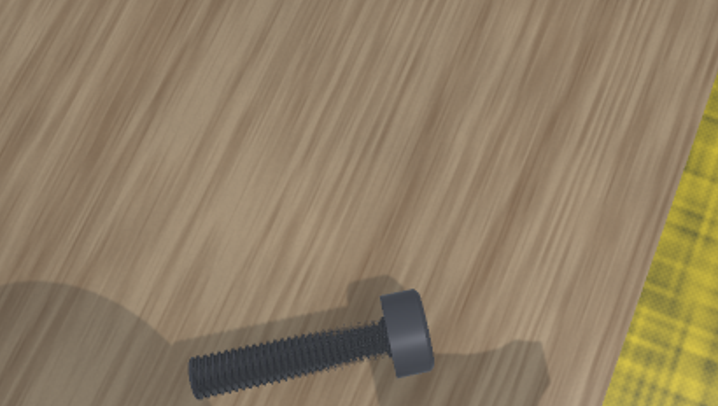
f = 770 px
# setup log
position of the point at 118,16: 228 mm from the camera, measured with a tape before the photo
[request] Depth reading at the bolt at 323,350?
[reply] The depth is 190 mm.
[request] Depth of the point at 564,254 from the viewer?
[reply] 207 mm from the camera.
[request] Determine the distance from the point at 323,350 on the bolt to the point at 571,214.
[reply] 78 mm
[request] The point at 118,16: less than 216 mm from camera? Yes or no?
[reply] No
